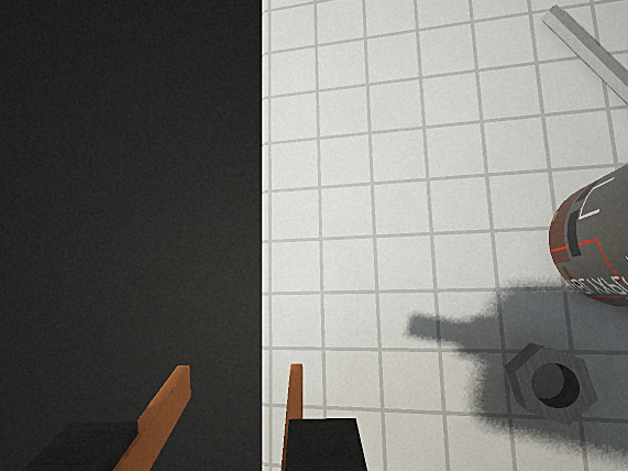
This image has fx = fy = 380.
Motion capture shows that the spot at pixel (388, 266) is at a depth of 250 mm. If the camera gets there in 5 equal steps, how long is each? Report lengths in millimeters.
It works out to 50 mm.
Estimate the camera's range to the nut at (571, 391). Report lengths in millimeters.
The camera is 212 mm from the nut at (571, 391).
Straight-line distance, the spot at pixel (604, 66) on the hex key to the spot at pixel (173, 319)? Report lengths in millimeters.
It comes to 1694 mm.
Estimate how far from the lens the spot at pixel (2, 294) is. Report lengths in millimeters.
That's 1847 mm.
